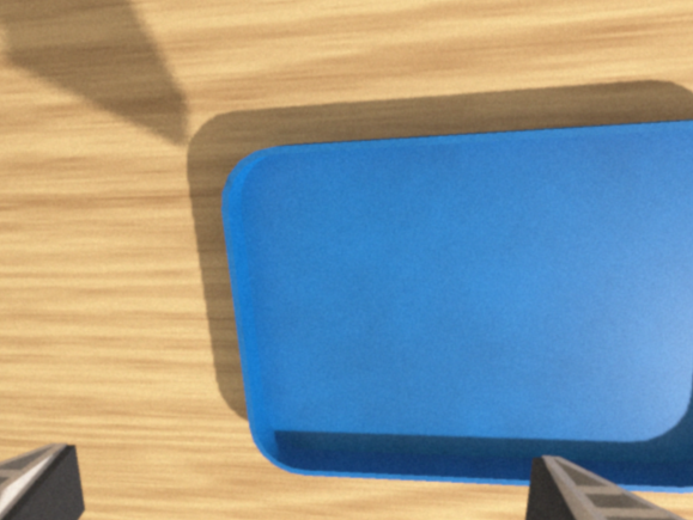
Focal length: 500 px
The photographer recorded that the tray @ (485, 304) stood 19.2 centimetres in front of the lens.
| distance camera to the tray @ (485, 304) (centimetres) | 19.2 |
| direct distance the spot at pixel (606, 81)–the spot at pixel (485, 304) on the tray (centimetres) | 8.7 |
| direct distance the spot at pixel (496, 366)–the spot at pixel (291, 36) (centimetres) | 14.7 |
